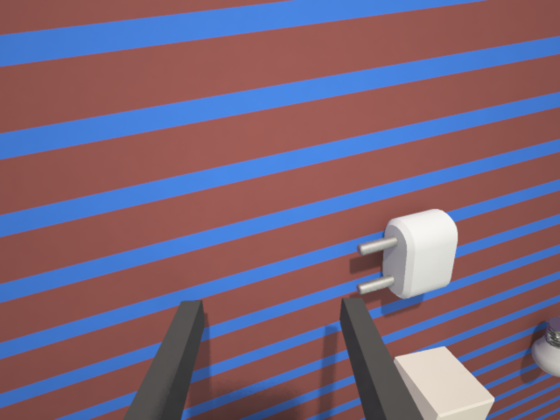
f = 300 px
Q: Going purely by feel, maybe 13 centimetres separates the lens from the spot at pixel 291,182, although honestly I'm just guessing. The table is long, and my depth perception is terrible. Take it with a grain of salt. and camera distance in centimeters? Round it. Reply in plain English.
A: Seen from the camera, the spot at pixel 291,182 lies at a depth of 11 centimetres.
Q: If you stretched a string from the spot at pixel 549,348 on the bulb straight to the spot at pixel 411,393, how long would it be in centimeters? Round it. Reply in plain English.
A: In the real scene, the spot at pixel 549,348 on the bulb and the spot at pixel 411,393 are separated by 11 centimetres, point to point.
